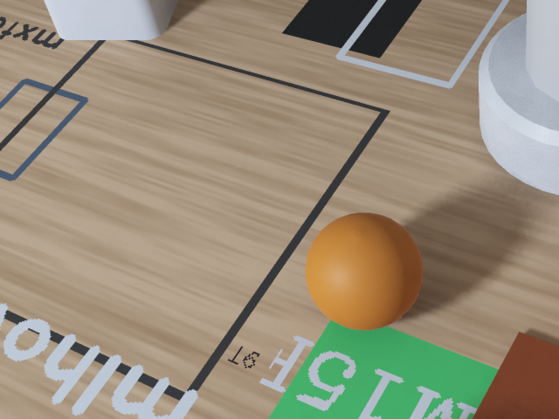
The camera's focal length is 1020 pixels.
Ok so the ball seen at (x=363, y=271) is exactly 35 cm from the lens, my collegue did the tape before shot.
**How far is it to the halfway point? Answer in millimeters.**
175 millimetres

